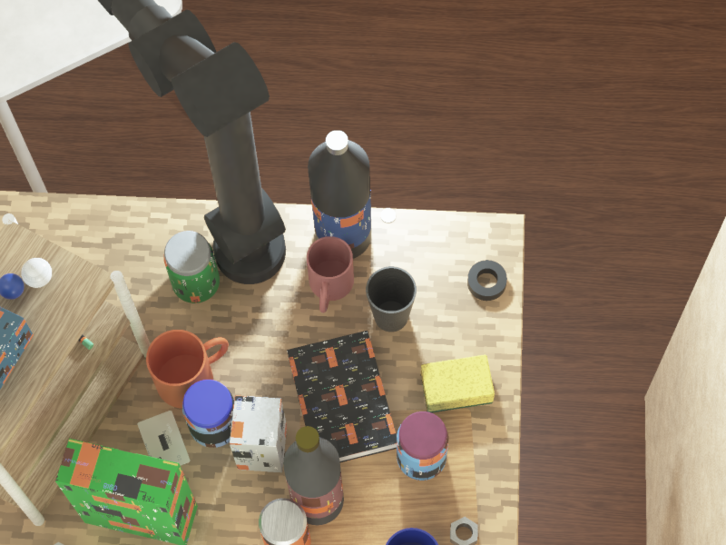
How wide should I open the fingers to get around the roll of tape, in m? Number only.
0.06
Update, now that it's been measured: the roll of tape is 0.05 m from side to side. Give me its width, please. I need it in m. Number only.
0.05
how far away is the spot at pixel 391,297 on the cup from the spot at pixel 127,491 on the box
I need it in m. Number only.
0.46
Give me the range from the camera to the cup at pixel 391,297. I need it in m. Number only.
2.04
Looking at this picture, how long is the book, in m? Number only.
0.16
